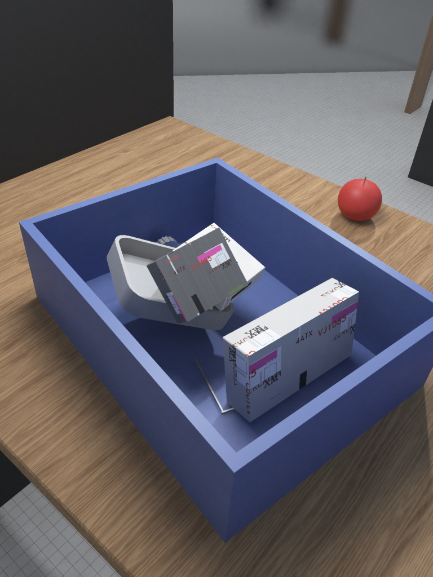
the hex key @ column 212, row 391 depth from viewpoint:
23 inches
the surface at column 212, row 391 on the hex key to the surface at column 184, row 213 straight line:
12 inches
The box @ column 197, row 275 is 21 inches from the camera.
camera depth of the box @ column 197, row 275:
21 inches
